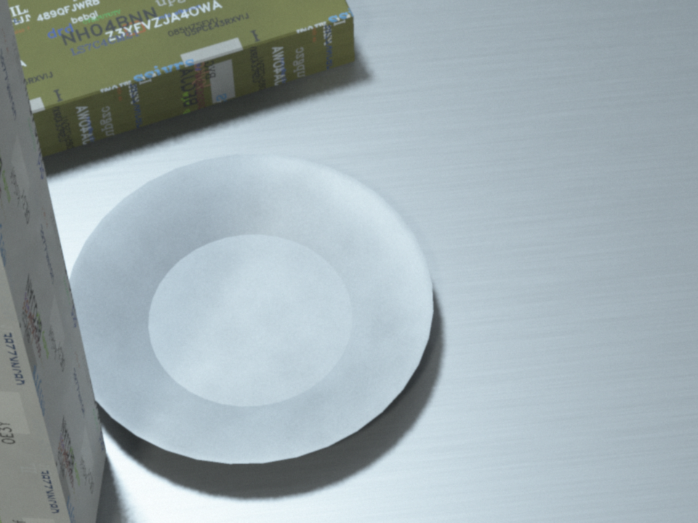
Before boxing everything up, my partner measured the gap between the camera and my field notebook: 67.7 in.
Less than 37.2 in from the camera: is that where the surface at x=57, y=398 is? Yep
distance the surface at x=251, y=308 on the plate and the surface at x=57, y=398 6.2 in
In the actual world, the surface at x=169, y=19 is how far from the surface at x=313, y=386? 7 in
